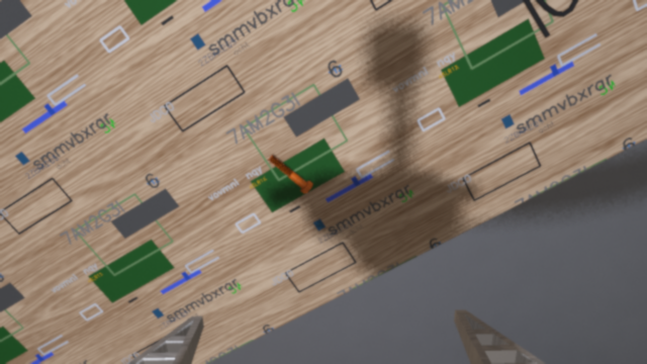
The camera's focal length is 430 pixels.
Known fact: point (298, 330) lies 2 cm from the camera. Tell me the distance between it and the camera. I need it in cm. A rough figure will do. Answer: 2 cm can't be right. It looks like about 134 cm.
